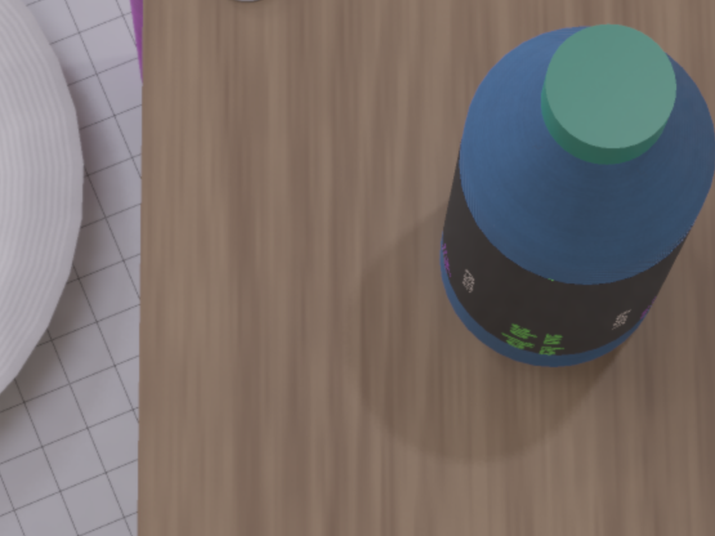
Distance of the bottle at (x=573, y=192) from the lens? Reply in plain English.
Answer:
Maybe 69.6 cm.
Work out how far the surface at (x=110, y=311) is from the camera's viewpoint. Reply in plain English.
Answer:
Estimated at 101.8 cm.
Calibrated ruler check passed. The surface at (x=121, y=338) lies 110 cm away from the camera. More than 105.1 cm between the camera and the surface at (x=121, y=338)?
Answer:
yes
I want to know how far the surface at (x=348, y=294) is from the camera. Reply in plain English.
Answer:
The depth is 89 cm.
